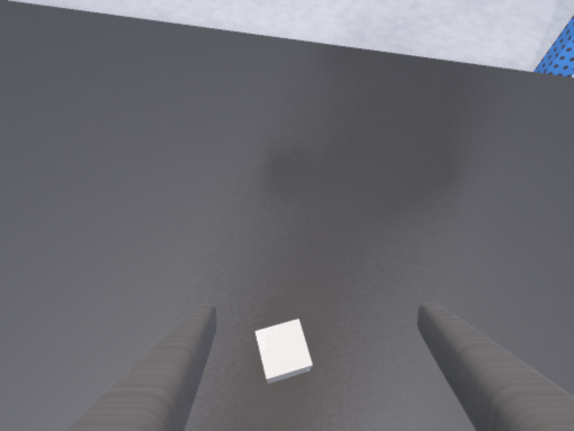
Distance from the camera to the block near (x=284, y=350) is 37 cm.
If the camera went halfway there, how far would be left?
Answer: That comes to 18.5 cm.
